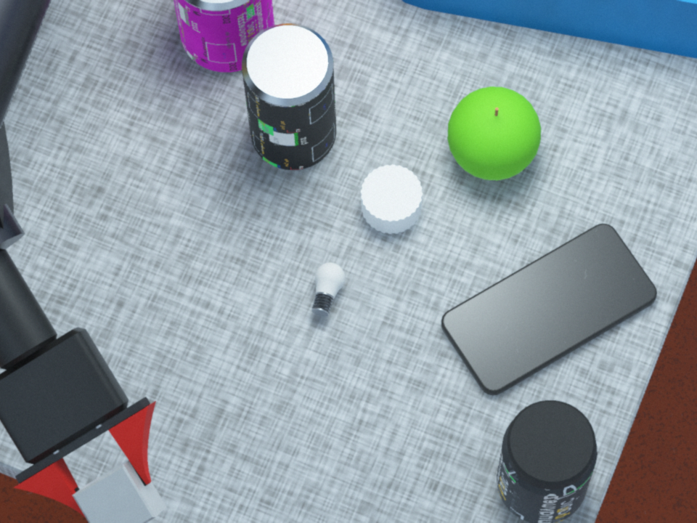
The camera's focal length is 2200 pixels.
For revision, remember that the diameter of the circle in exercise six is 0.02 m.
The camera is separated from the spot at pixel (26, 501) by 2.54 m.
